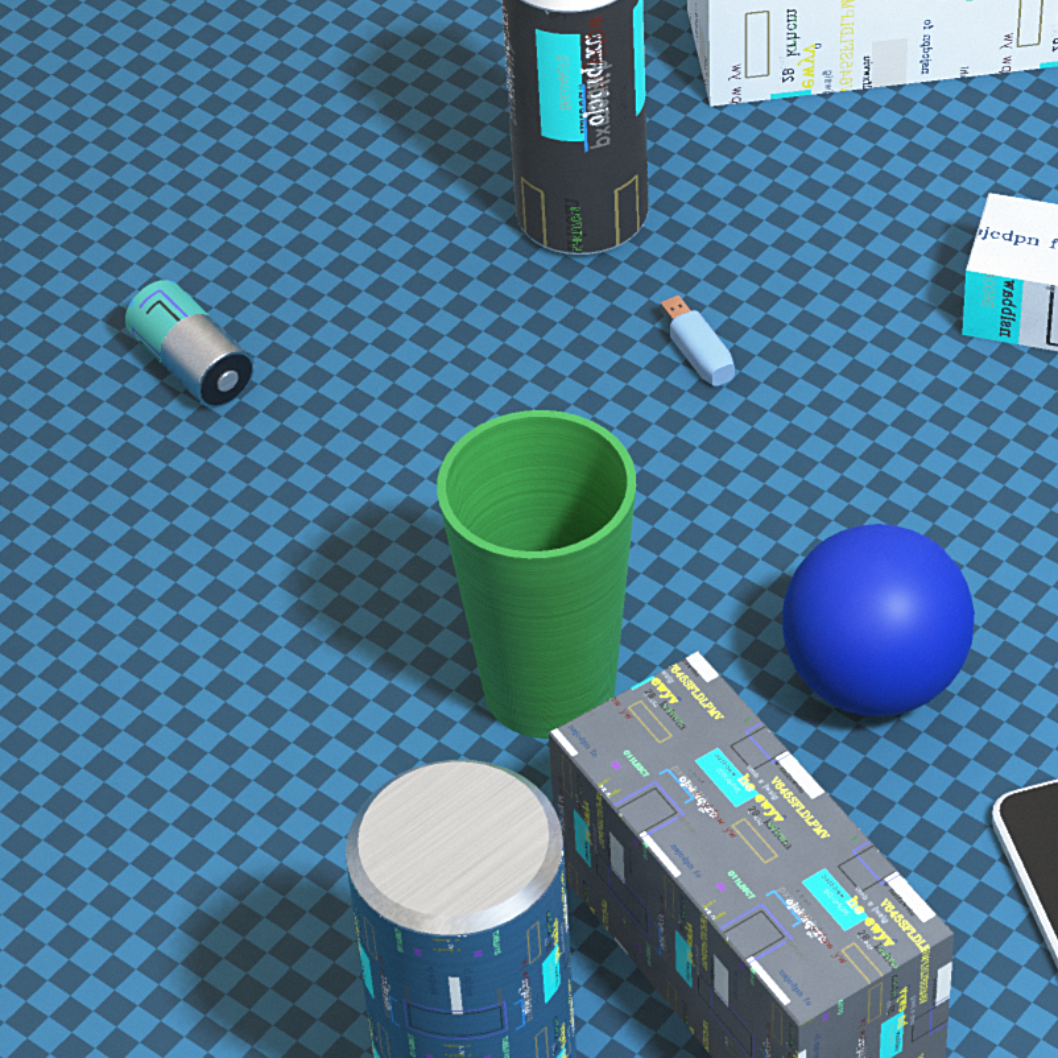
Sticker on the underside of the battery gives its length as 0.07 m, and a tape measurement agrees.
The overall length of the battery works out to 0.07 m.
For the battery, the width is 0.03 m.
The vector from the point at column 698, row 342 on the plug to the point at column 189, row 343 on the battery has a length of 0.24 m.
